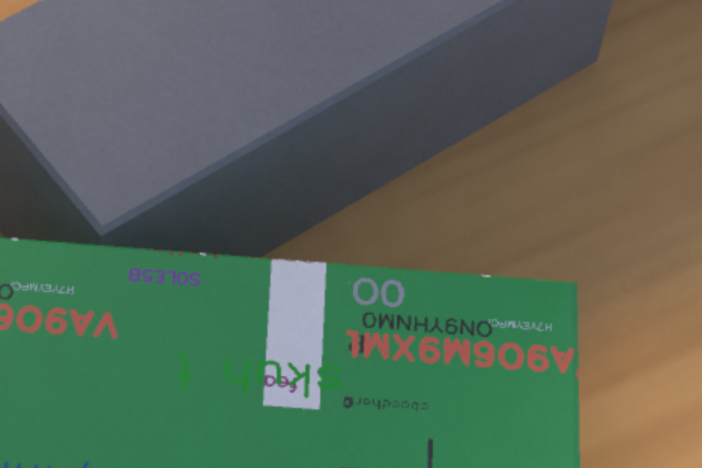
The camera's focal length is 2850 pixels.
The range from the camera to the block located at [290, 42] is 0.348 m.
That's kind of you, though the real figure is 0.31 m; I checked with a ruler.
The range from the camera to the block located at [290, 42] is 0.31 m.
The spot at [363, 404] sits 0.285 m from the camera.
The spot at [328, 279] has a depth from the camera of 0.293 m.
